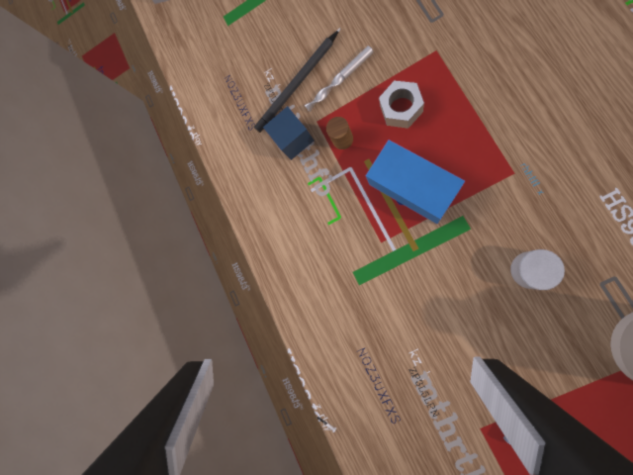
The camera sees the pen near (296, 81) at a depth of 42 cm.
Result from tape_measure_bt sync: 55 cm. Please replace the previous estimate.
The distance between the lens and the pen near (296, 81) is 55 cm.
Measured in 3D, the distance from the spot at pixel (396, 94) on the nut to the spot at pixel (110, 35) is 183 cm.
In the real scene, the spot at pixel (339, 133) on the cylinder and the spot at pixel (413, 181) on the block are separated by 12 cm, point to point.
